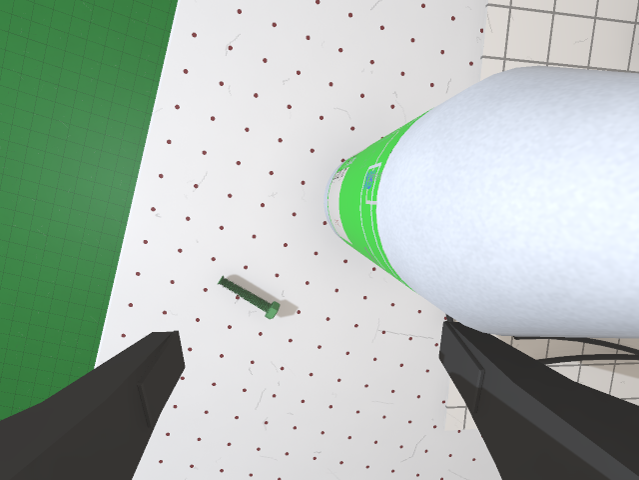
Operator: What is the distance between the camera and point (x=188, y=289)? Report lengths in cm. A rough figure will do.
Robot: 17 cm.
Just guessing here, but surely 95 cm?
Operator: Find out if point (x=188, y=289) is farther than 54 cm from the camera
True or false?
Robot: False.
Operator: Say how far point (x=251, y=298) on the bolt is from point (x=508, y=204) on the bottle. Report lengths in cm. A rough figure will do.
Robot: 15 cm.
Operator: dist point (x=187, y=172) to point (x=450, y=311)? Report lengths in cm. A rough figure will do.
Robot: 15 cm.
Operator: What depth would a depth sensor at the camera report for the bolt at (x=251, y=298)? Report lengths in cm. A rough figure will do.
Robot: 17 cm.
